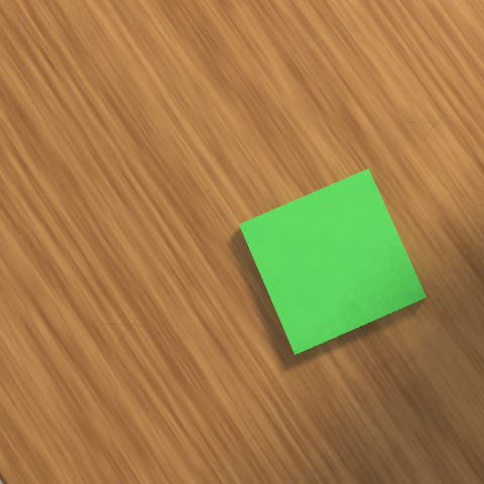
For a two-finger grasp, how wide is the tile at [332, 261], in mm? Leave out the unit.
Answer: 61
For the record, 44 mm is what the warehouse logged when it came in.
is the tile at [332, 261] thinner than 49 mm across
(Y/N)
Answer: Y
